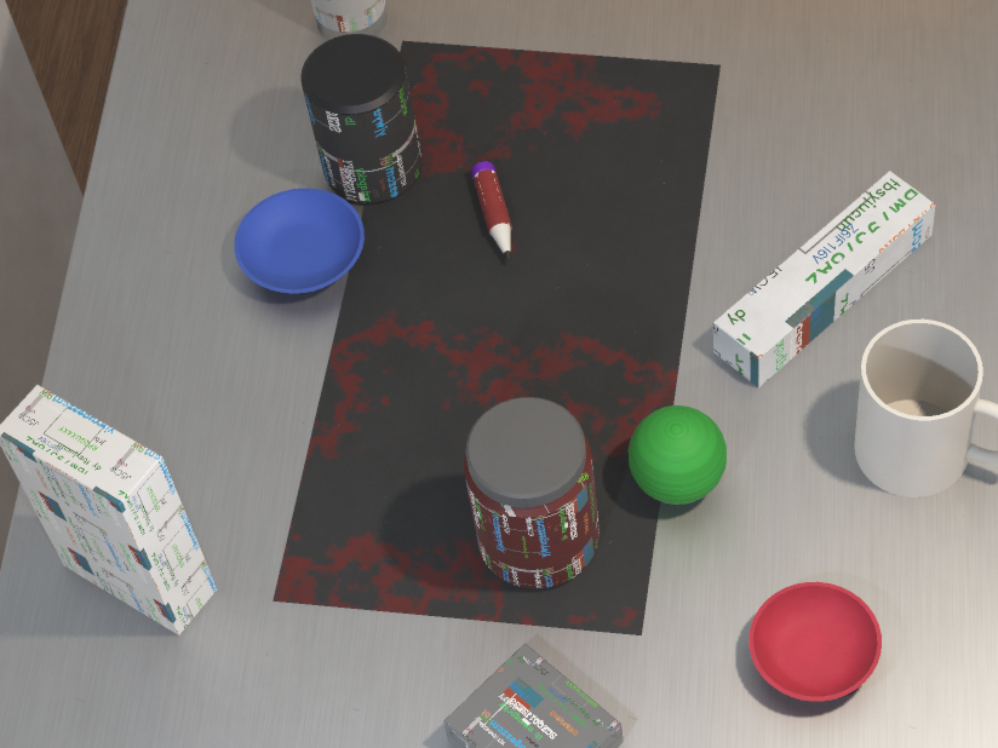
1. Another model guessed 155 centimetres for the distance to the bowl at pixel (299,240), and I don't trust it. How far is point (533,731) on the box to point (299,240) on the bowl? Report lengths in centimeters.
45 centimetres
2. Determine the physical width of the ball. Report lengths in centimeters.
6 centimetres
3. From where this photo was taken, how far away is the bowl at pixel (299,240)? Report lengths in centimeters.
168 centimetres
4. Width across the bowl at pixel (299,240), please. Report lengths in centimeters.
9 centimetres
